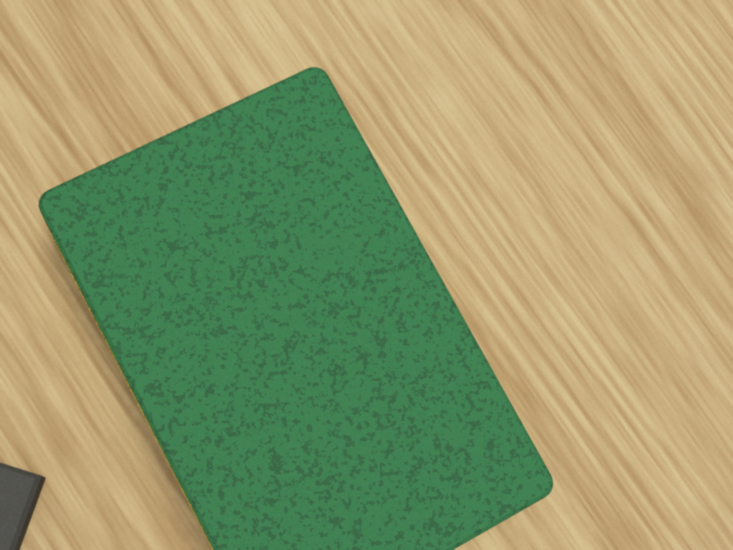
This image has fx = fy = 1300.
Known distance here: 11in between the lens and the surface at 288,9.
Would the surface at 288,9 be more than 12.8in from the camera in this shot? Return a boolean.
false
